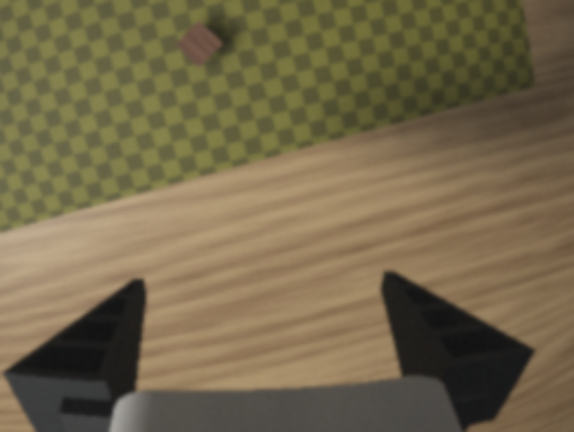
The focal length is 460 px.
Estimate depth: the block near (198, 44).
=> About 24.8 cm.
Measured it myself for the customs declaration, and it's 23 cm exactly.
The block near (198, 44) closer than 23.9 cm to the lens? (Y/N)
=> Y.
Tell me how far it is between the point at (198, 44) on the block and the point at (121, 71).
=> About 5.1 cm.
